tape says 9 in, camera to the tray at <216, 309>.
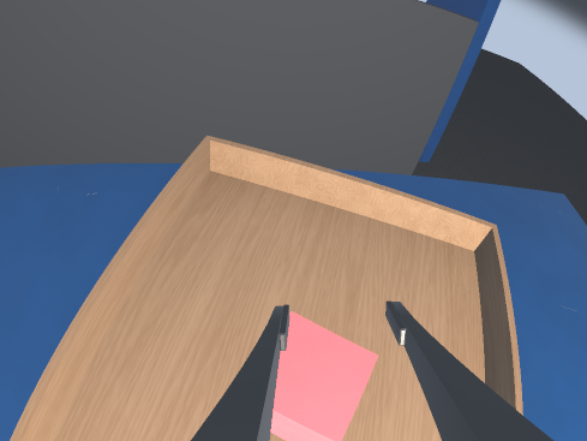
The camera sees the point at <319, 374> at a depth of 6 in.
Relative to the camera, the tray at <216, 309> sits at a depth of 9 in.
